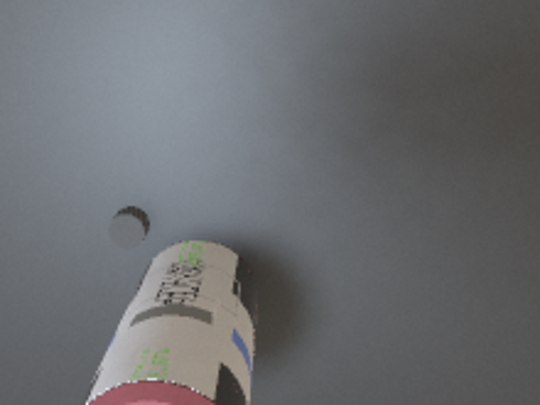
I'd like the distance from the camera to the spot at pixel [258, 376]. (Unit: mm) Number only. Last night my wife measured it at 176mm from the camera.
176
